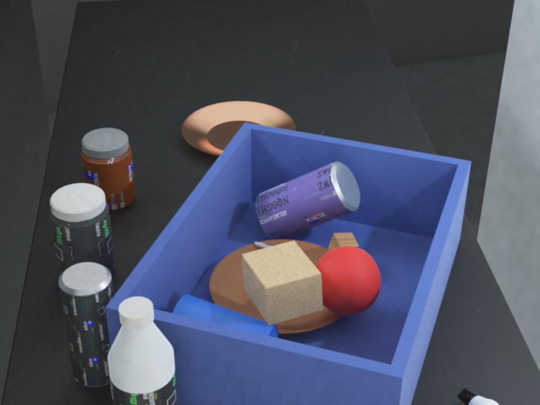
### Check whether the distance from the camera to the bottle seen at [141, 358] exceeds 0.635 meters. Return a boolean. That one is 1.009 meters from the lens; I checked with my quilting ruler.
true

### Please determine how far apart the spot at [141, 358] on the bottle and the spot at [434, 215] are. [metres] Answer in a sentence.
The segment joining the spot at [141, 358] on the bottle and the spot at [434, 215] has a length of 0.628 meters.

